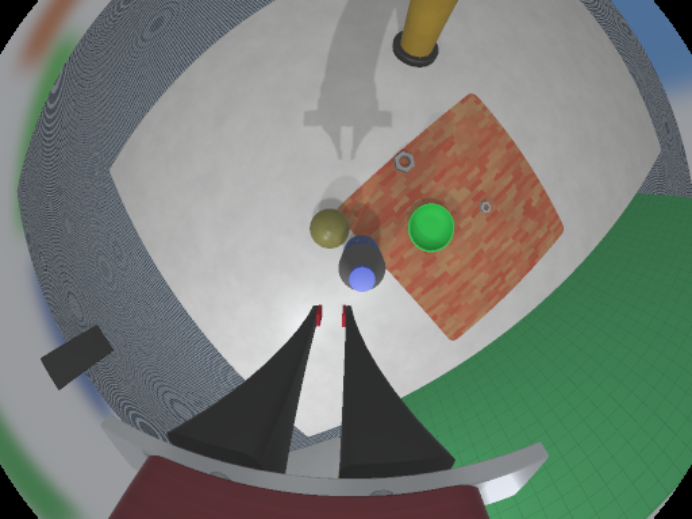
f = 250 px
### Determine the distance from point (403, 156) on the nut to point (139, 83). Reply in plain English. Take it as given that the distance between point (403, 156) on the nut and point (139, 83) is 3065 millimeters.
It's 3065 millimeters, as stated.

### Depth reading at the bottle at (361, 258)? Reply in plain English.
That's 419 millimeters.

